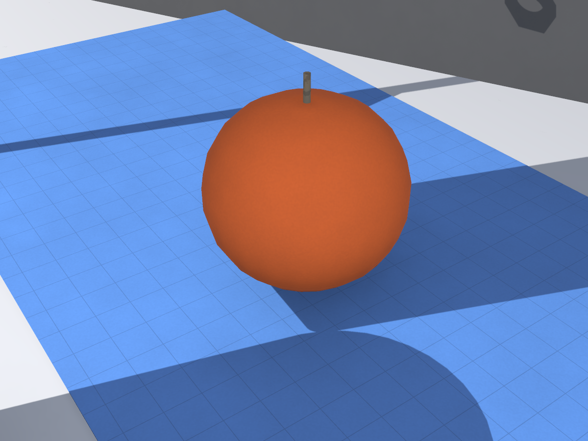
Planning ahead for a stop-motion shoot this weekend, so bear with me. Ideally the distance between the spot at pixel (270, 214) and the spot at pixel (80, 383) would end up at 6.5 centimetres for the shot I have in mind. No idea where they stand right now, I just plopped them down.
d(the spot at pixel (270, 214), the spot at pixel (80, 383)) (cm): 8.1
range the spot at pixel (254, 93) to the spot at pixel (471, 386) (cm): 23.2
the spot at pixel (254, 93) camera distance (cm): 40.3
